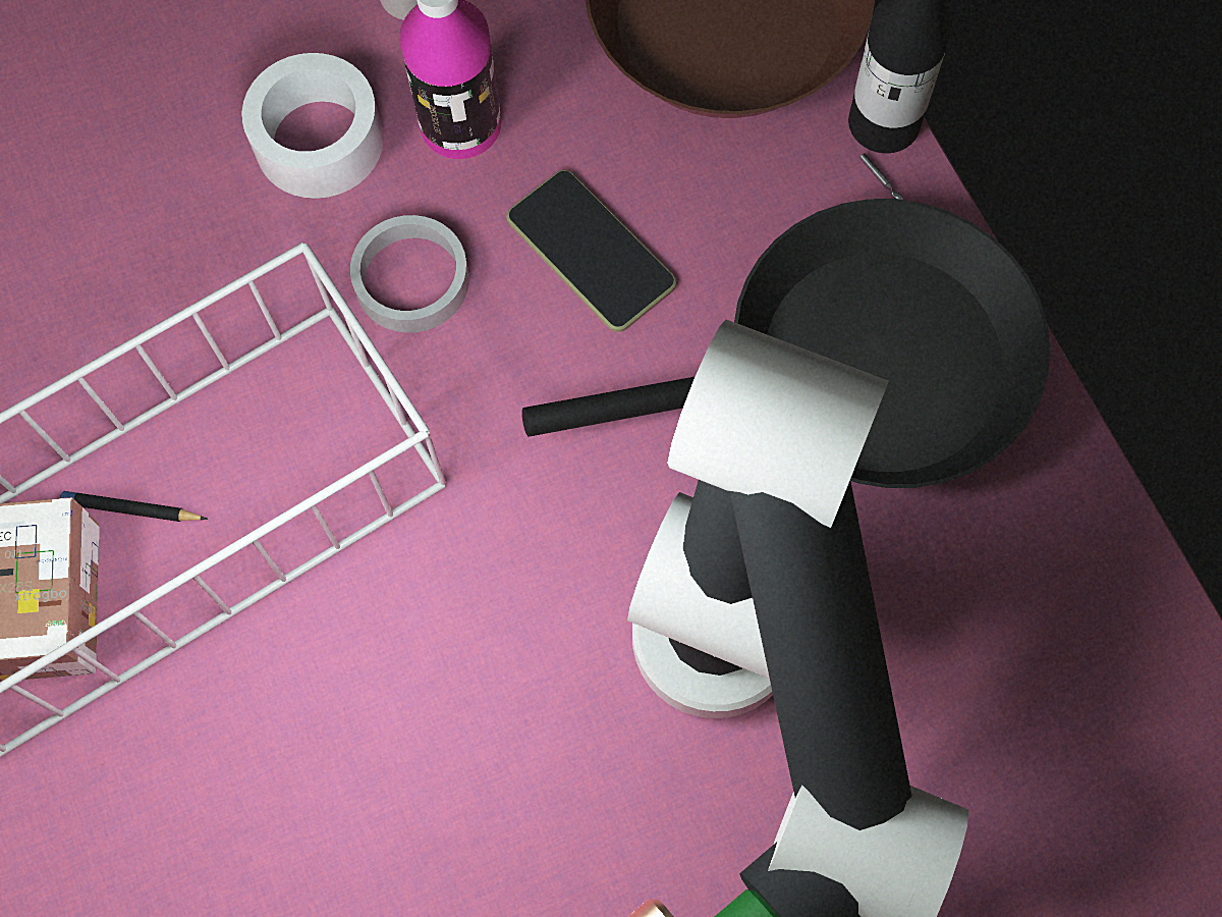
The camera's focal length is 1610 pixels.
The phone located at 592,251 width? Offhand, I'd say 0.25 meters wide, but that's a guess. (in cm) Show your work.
Distance ≈ 129.2 cm
Opposite edges: (562, 278), (620, 221)
Apparent size = √((620 - 562)² + (278 - 221)²) = 81 px
True size = distance × apparent size / focal length = 129.2 × 81 / 1610 = 6.5 cm
